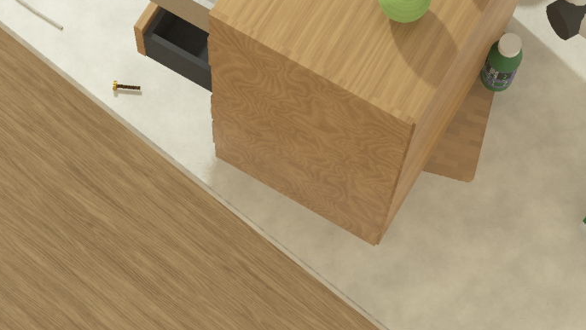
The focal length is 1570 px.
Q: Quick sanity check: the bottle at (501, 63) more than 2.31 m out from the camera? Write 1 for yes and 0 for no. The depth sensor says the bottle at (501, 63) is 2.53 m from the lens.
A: 1
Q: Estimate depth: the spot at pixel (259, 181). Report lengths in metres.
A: 2.58 m
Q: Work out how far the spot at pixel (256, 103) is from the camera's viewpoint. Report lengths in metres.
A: 2.24 m
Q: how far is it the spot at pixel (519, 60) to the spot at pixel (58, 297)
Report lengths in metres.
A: 1.24 m
